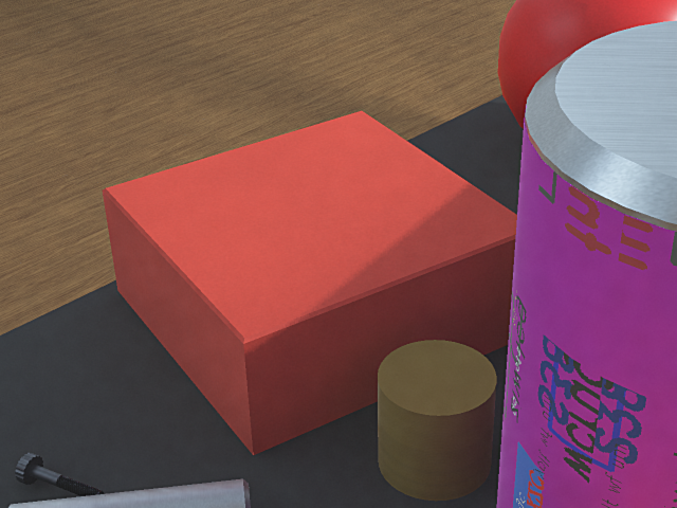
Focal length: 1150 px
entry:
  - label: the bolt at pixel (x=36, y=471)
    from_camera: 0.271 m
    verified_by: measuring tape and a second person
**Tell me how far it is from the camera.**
0.271 m.

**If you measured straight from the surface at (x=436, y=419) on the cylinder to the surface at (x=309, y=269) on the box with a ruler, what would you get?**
~0.053 m.

